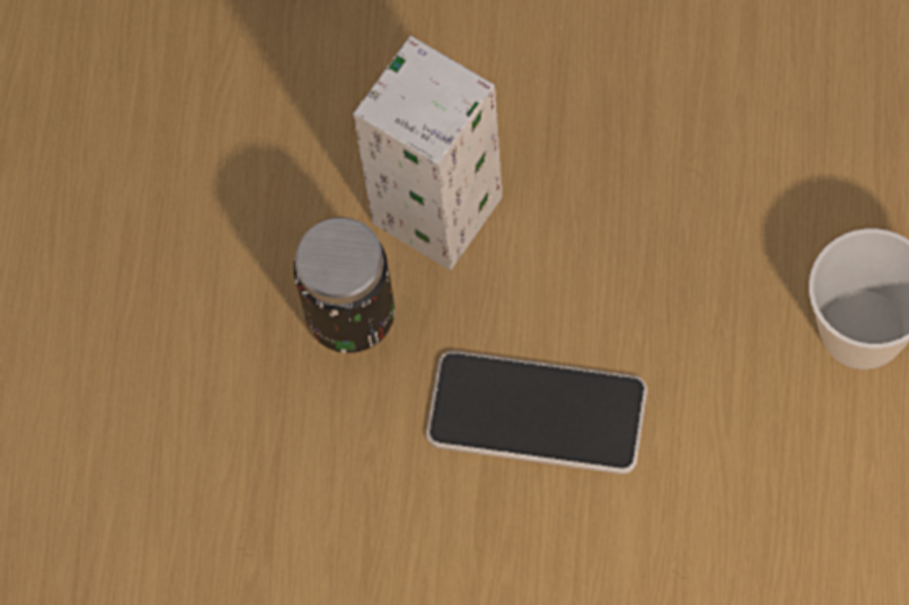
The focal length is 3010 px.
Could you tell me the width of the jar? roughly 0.06 meters
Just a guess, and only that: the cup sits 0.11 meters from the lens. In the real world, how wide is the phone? roughly 0.07 meters
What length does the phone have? roughly 0.15 meters
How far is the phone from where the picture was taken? roughly 2.15 meters
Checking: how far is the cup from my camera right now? roughly 2.18 meters
